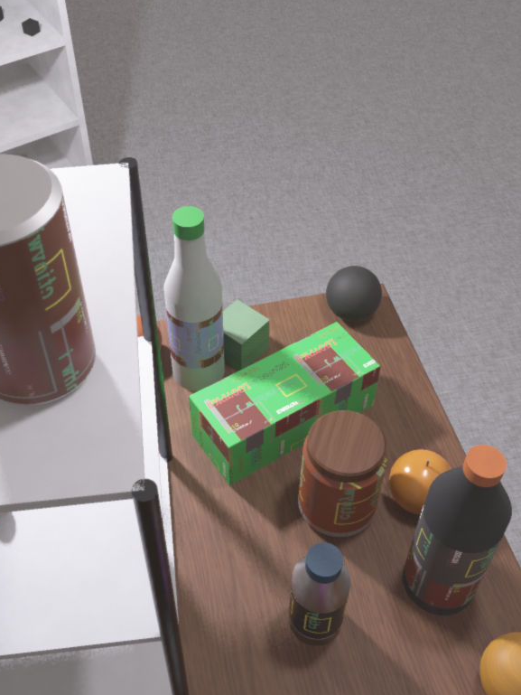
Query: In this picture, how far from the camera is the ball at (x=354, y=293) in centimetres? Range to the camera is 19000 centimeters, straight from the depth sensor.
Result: It looks closer to 95.8 centimeters, so I'd double-check that 19000 centimeters.
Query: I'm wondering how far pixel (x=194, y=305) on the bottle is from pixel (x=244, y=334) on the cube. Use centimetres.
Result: I'd say 11.1 centimeters.
